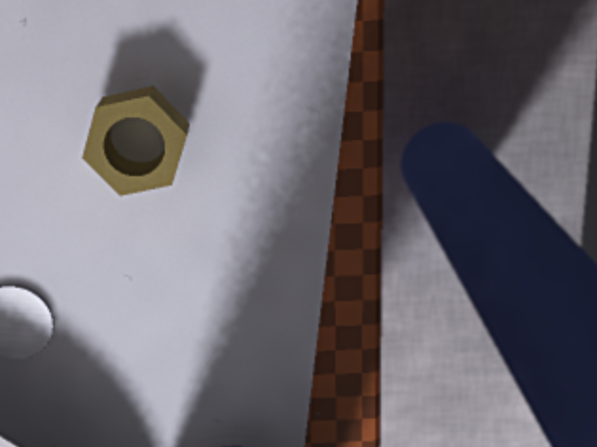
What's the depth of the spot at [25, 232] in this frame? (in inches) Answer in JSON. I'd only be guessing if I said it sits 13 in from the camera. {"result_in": 10.4}
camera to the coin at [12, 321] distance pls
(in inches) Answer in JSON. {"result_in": 10.7}
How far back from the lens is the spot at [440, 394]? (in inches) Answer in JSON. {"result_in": 42.5}
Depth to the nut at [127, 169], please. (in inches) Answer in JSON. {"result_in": 9.8}
